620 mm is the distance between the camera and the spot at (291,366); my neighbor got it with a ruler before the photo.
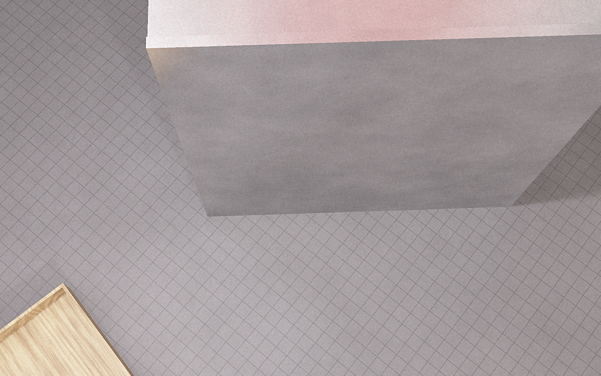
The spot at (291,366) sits 620 mm from the camera.
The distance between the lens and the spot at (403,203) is 642 mm.
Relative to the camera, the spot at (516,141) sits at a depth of 520 mm.
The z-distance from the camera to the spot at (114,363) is 616 mm.
